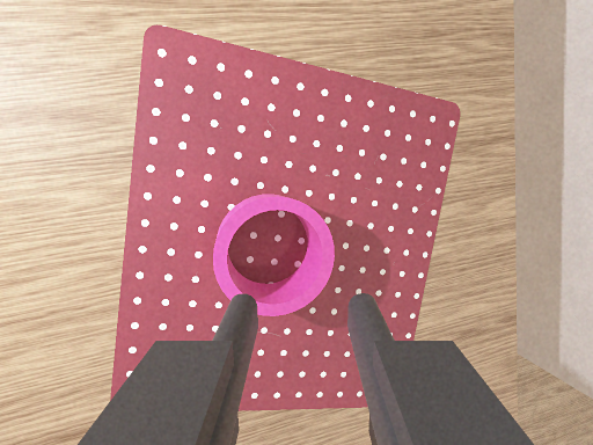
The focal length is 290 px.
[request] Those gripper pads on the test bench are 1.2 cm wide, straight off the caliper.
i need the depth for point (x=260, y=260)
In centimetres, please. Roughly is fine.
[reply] 28 cm
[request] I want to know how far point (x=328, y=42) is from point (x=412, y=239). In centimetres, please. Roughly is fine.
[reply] 21 cm
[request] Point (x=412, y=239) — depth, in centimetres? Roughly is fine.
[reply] 31 cm
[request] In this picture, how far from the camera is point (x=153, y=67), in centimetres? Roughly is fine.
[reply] 23 cm
